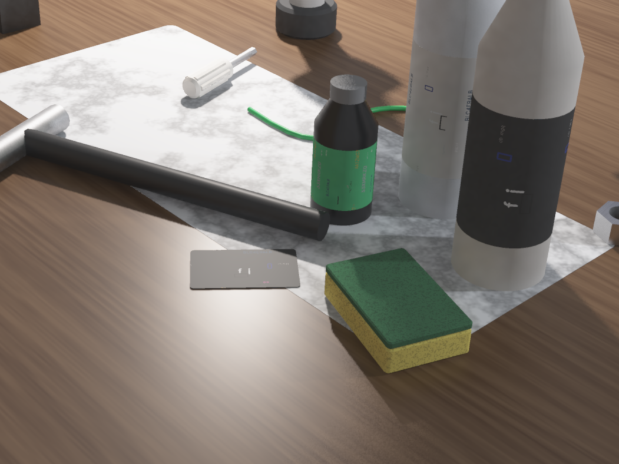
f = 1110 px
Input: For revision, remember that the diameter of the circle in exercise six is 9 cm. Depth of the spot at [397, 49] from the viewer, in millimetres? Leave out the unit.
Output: 1279
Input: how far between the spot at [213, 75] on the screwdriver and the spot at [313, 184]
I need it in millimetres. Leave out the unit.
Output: 260
